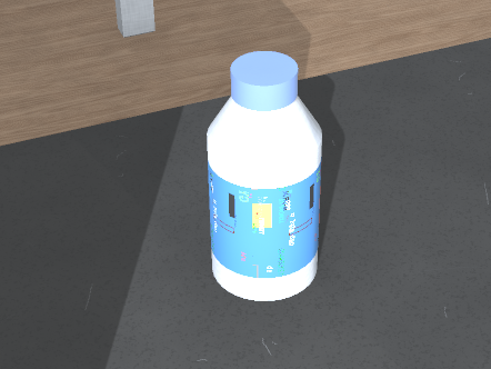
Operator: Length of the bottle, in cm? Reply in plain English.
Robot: The true length of the bottle, not its pixel size, is 12.3 cm.
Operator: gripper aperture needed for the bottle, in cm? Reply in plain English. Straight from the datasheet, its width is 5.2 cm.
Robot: In reality, the bottle is 5.2 cm wide.
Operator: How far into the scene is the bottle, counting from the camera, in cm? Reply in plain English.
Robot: The range from the camera to the bottle is 49.4 cm.
